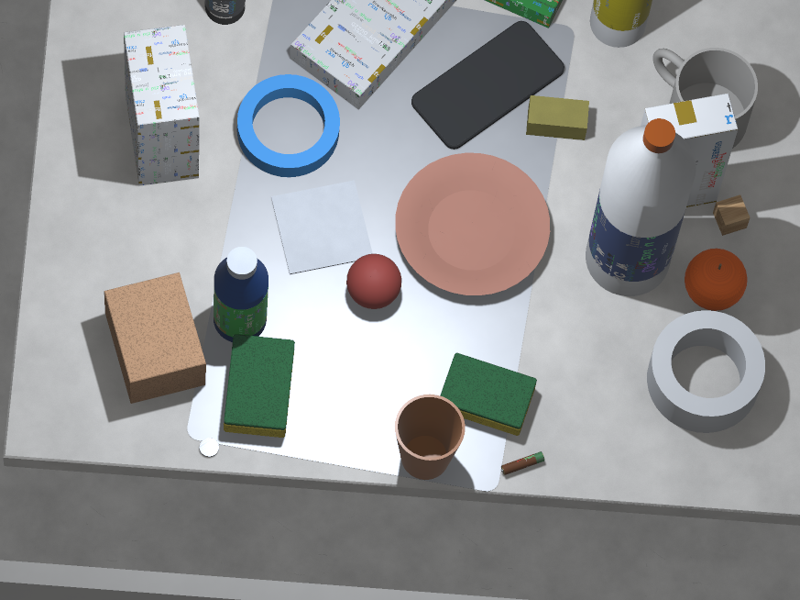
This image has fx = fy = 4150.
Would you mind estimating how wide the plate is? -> 16cm
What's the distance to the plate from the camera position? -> 431cm
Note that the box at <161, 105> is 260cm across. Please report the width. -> Roughly 7cm. The 260cm figure must have the wrong number or unit.
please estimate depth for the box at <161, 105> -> 419cm
